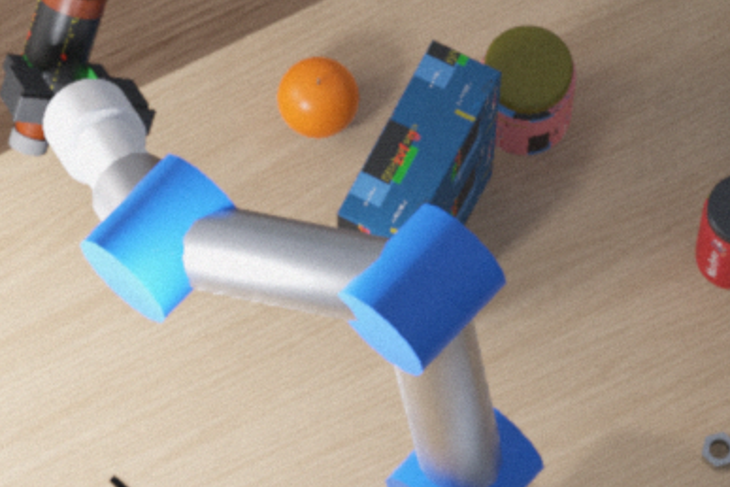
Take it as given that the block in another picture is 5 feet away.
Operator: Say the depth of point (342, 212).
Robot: 14 feet
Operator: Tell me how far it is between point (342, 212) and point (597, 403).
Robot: 1 foot
